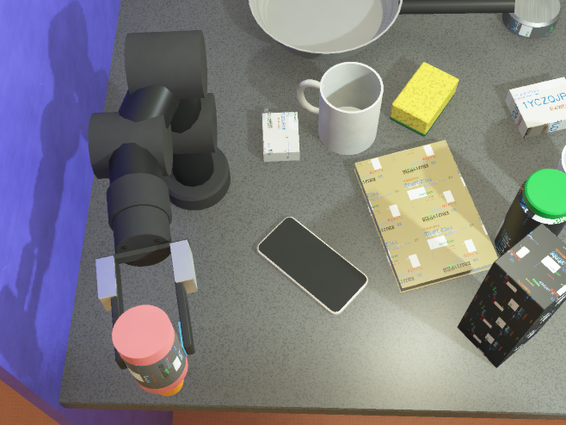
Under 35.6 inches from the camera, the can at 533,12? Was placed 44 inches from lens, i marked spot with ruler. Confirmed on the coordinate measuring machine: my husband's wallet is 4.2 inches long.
No
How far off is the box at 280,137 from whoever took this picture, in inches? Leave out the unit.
40.9
